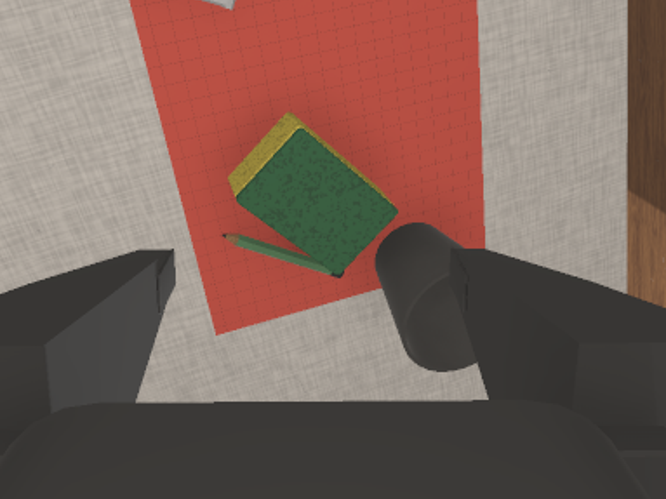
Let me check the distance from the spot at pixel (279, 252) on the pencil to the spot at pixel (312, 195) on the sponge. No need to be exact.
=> approx. 7 cm
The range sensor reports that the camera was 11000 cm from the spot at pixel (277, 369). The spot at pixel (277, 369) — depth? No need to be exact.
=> 11000 cm can't be right. It looks like about 58 cm.
